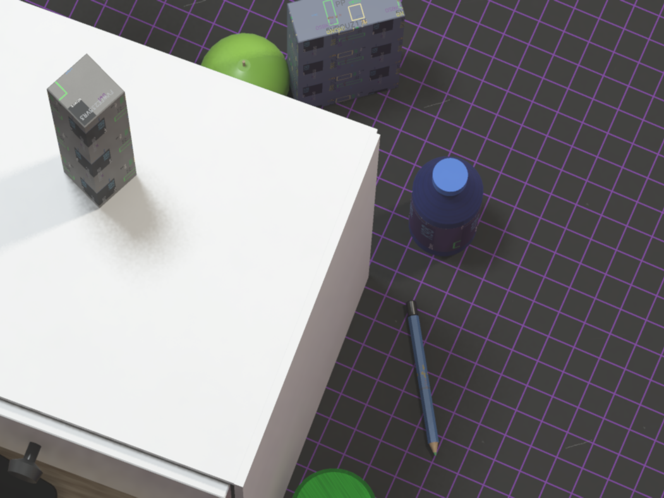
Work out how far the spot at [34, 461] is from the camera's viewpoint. 2.7 meters.
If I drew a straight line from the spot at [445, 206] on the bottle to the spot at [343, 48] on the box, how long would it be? 0.16 meters.
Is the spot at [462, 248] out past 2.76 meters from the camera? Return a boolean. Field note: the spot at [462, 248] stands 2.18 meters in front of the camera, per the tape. False.
